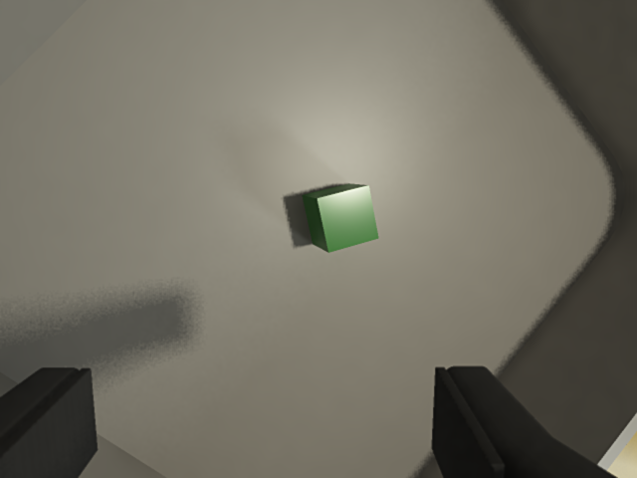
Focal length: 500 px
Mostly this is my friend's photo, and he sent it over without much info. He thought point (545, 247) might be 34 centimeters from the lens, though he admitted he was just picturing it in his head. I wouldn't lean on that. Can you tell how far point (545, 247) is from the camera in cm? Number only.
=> 25.7
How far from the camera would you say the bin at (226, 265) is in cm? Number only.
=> 20.9
